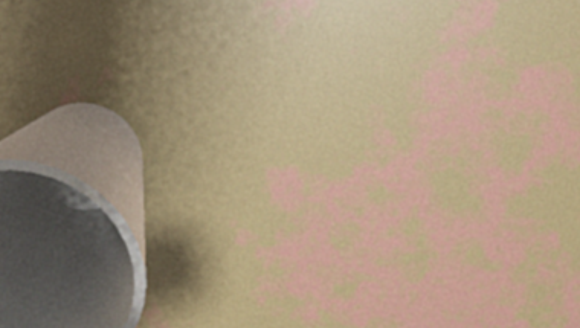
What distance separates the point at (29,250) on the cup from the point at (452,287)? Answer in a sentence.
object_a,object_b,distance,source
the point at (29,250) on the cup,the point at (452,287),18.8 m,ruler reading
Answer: That 18.8 m doesn't fit this picture. I'd estimate 18.8cm.
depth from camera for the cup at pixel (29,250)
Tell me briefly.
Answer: Depth: 22.2cm.
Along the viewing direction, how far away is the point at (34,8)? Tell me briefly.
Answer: Roughly 22.8cm.
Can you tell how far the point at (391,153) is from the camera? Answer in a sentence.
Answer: The depth is 27.1cm.
